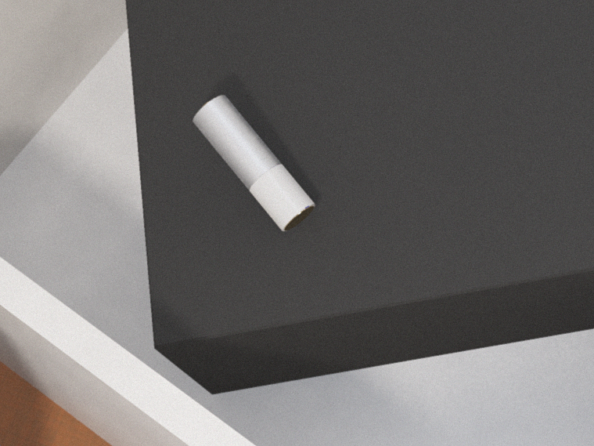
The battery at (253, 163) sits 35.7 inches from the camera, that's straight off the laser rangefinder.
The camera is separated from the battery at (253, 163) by 35.7 inches.
